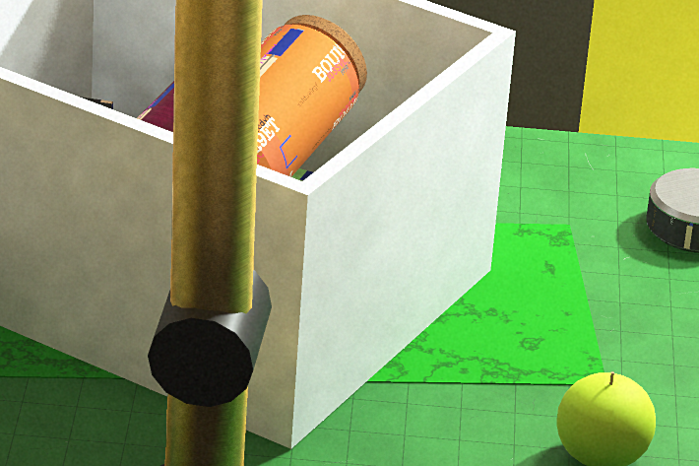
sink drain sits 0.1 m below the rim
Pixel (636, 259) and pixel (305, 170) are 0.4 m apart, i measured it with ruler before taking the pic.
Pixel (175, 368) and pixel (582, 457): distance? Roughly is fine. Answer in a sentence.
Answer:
I get 0.5 m.
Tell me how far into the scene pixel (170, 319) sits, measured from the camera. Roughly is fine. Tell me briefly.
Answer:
2.8 m from the camera.
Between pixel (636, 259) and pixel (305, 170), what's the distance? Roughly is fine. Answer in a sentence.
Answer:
I get 0.4 m.
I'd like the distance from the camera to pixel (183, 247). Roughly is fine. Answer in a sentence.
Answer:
The depth is 2.8 m.
